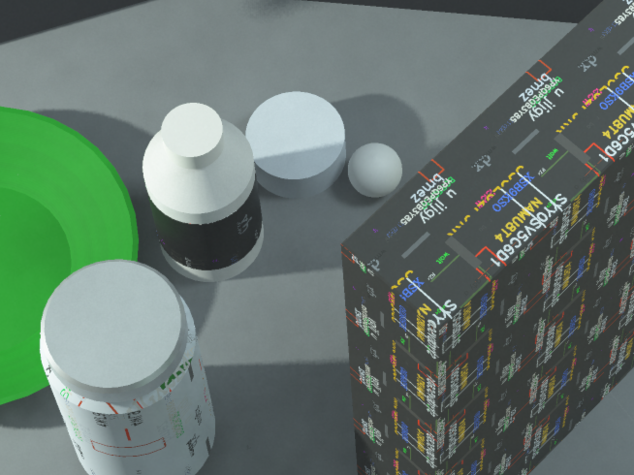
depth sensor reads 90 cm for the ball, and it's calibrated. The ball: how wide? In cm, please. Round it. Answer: about 2 cm
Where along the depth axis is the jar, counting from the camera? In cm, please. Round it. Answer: about 77 cm
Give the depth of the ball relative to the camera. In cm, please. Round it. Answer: 90 cm
